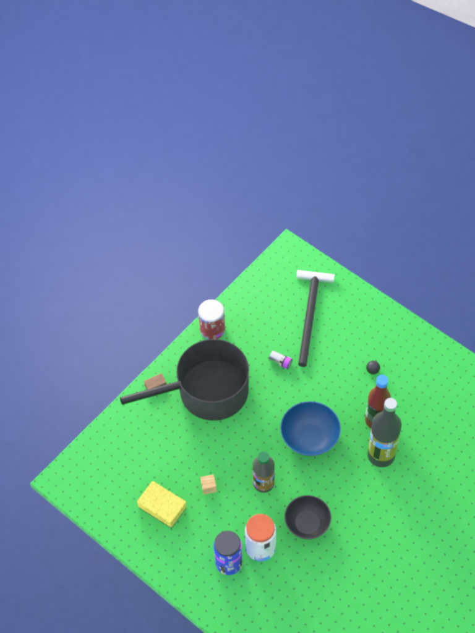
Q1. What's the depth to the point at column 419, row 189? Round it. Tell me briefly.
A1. Depth: 477 cm.

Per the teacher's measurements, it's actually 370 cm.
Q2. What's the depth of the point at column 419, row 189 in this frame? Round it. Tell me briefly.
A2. It's 370 cm away.

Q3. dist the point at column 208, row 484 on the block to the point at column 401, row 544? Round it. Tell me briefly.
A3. 41 cm

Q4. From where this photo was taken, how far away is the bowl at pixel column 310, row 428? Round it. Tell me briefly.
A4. 259 cm.

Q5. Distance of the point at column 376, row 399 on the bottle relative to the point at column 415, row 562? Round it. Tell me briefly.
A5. 34 cm

